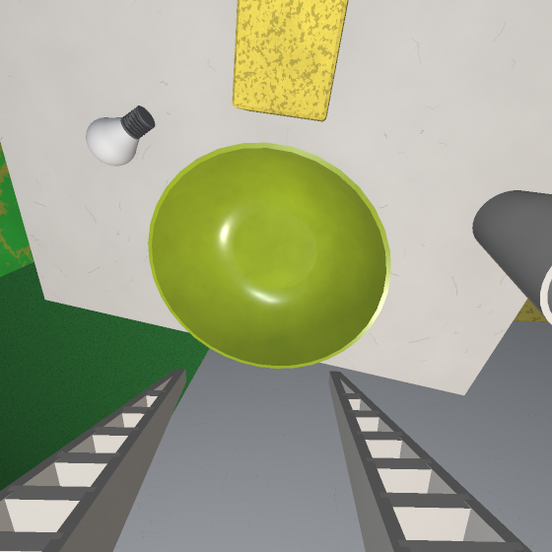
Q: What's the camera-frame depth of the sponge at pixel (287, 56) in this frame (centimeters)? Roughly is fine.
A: 17 centimetres.
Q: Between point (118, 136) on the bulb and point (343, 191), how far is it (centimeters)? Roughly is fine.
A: 17 centimetres.
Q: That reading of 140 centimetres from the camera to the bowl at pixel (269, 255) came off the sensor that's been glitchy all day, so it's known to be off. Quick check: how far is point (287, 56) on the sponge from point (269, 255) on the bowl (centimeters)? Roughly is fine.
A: 14 centimetres.
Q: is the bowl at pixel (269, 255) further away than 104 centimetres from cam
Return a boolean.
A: False
